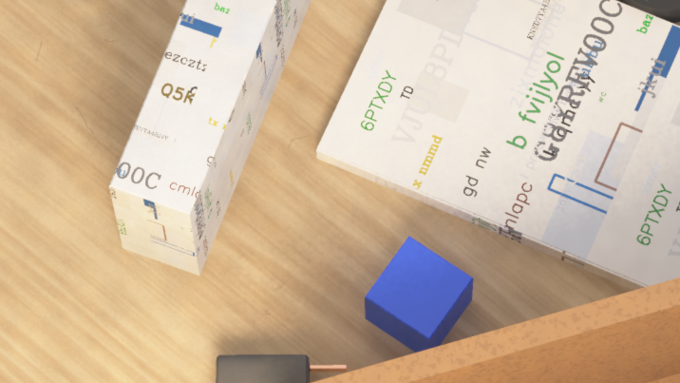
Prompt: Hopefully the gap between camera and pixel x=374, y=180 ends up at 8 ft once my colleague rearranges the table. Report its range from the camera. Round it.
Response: 6 ft

